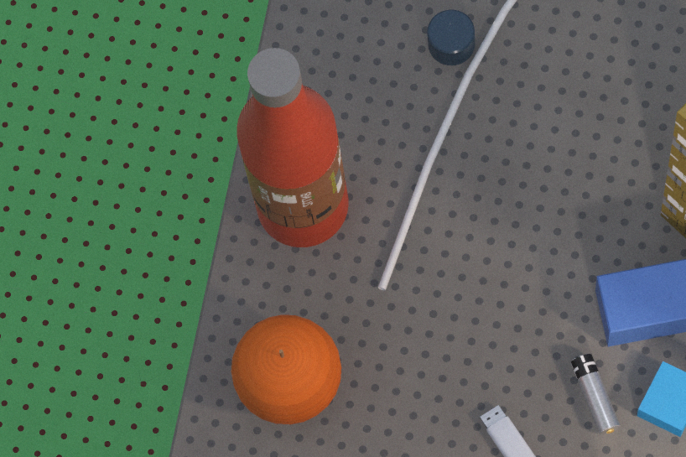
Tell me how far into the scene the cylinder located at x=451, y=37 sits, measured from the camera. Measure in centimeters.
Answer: 180 centimeters
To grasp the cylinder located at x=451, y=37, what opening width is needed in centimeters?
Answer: 3 centimeters
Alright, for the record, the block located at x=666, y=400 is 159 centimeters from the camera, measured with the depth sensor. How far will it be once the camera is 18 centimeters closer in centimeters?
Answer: 141 centimeters
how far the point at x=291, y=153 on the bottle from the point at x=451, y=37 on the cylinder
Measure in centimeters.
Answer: 19 centimeters
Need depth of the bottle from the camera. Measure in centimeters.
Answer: 152 centimeters
